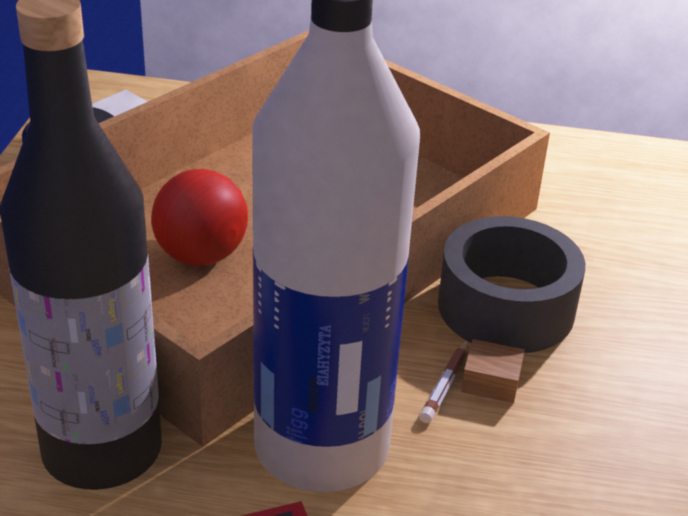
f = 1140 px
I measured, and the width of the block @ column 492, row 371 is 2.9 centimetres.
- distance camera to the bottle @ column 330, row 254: 48 centimetres
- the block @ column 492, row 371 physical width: 2.9 centimetres
